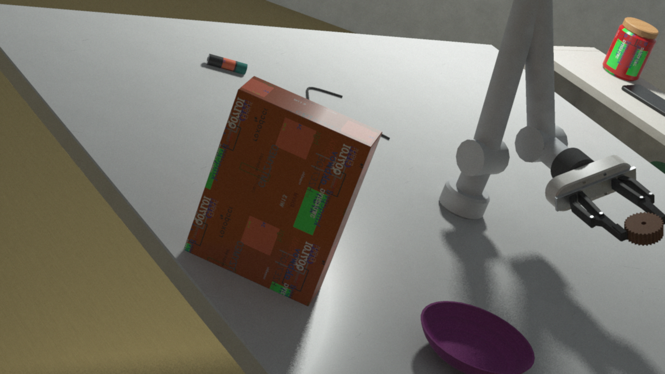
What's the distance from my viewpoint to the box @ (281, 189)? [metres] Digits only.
1.63

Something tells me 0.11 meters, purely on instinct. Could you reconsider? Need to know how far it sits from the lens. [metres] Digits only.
1.63

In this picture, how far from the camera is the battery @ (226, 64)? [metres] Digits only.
2.24

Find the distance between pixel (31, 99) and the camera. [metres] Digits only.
1.95

